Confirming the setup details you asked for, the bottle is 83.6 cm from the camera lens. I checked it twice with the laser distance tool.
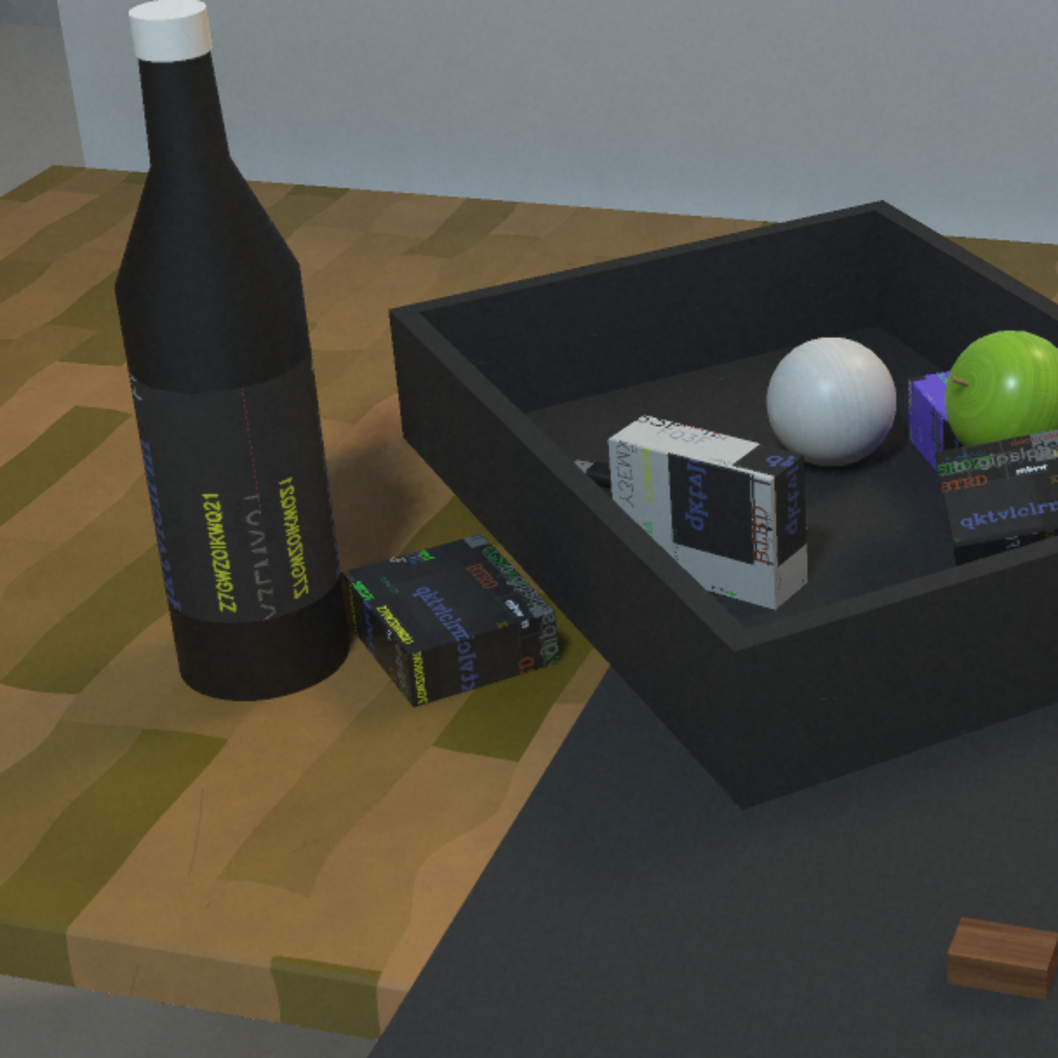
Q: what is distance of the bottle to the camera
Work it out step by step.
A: Depth ≈ 83.6 cm (from the question)
There's nothing to calculate: the depth is 83.6 cm.
